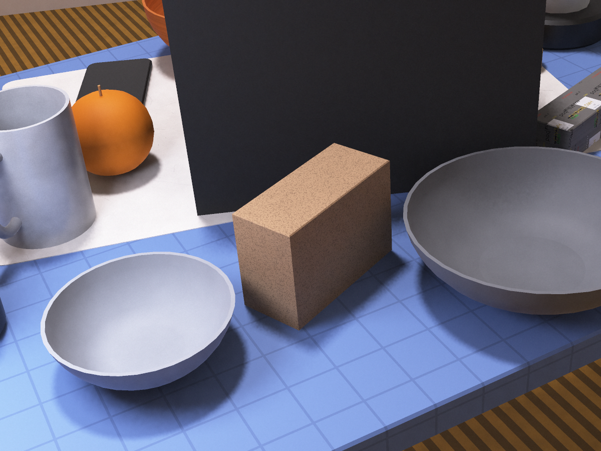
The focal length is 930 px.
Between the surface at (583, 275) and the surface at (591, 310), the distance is 3.7 centimetres.
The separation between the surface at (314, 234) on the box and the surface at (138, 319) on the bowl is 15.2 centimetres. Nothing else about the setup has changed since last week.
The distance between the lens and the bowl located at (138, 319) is 69.7 centimetres.
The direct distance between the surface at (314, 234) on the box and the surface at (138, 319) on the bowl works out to 15.2 centimetres.
